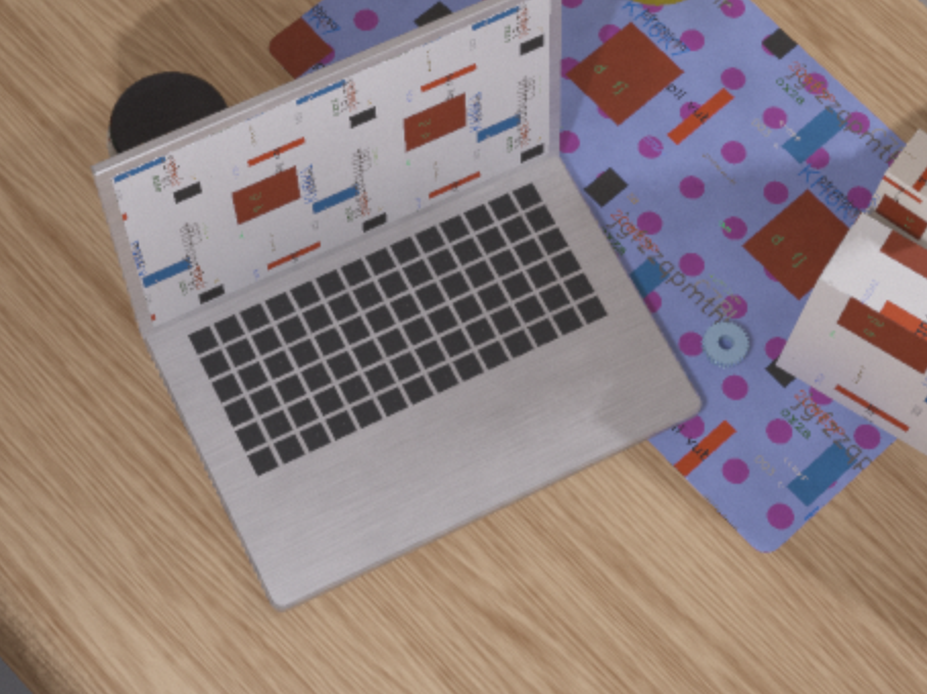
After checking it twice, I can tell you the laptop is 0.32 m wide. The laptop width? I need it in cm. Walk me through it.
Real size ≈ 32.0 cm (from the question)
No estimate is needed, so the answer is 32.0 cm.
